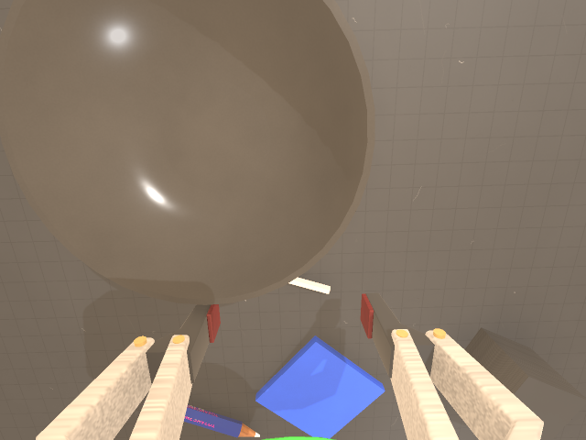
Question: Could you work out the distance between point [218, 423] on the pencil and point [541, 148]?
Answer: 272 millimeters.

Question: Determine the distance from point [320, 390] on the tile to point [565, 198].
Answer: 196 millimeters.

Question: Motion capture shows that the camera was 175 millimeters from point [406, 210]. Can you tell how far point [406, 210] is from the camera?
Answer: 175 millimeters.

